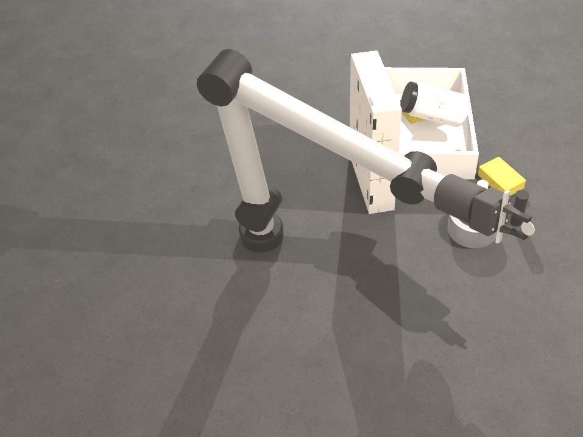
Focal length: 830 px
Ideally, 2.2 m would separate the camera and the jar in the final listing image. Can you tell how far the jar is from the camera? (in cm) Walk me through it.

Real size ~ 7.2 cm
Opposite edges: (430, 120), (439, 87)
Apparent size = sqrt((439 - 430)**2 + (120 - 87)**2) = 34 px
Distance = focal length * real size / apparent size = 830 * 7.2 / 34 = 175.8 cm
